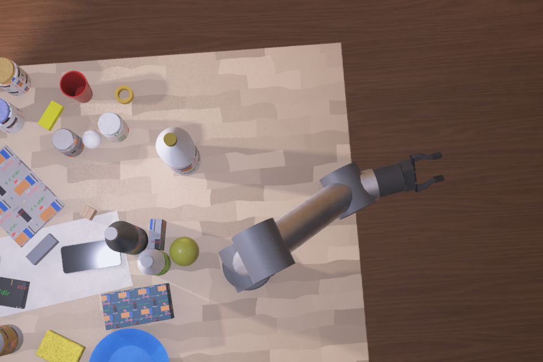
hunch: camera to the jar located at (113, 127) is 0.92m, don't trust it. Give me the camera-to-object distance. 2.01m
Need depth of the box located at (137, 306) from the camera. 1.99m
